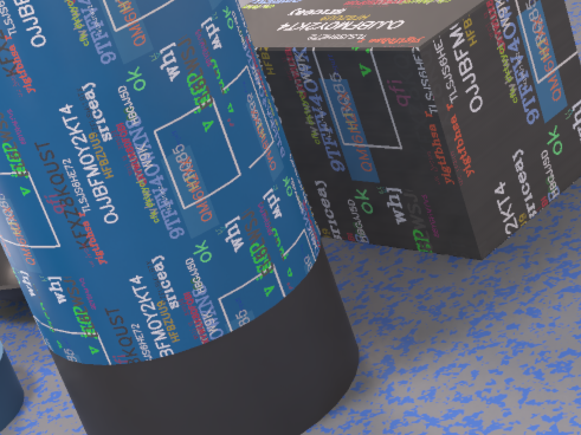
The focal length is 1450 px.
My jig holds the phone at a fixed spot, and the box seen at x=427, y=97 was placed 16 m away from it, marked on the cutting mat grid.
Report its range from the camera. Roughly 0.452 m. The 16 m figure must have the wrong number or unit.
